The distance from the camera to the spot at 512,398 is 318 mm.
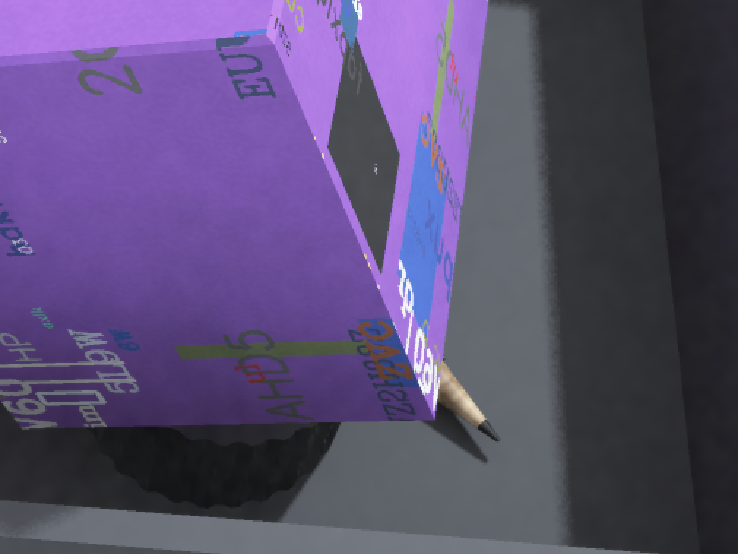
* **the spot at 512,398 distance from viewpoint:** 318 mm
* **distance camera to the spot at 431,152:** 252 mm
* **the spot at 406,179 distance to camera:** 239 mm
